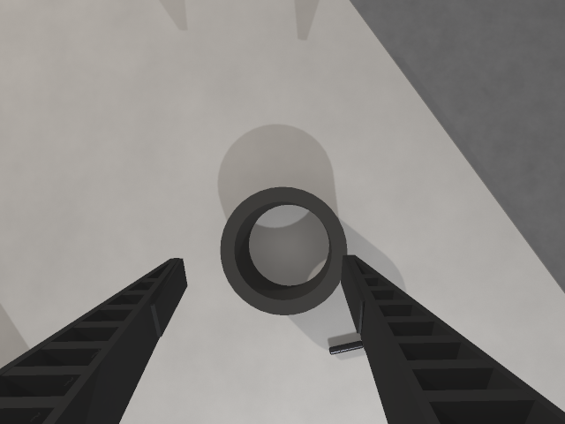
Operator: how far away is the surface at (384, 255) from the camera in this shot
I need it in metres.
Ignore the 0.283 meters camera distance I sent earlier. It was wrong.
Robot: roughly 0.254 meters
